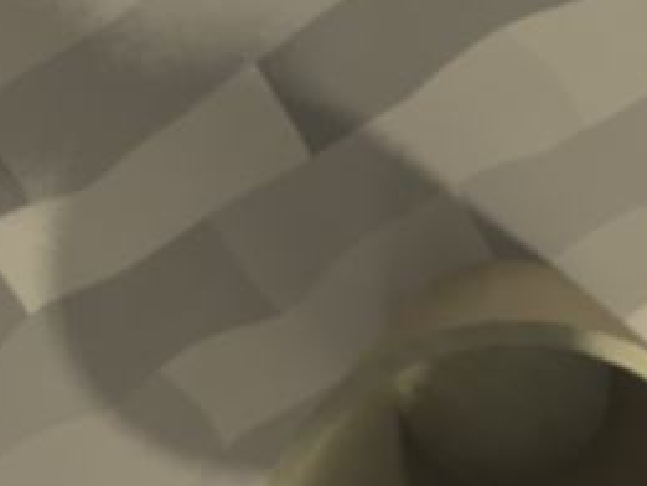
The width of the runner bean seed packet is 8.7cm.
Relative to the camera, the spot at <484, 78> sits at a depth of 26cm.
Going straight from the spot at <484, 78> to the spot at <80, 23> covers 8cm.
